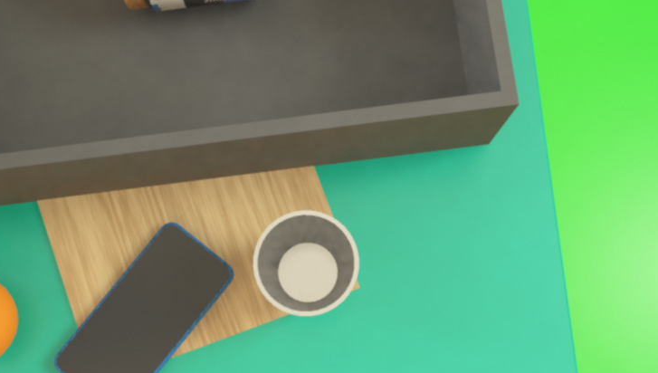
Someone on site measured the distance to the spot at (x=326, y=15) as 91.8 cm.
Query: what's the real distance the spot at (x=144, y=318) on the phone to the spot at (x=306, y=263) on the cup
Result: 15.5 cm.
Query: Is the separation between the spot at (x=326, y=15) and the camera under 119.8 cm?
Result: Yes.
